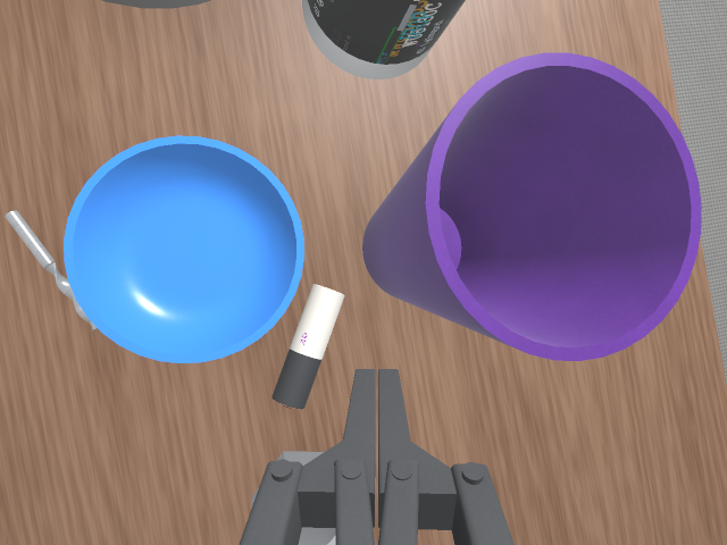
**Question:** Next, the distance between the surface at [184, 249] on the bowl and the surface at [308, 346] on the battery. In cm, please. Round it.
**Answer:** 6

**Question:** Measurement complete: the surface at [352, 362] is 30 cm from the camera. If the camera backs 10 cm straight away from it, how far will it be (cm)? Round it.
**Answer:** 40

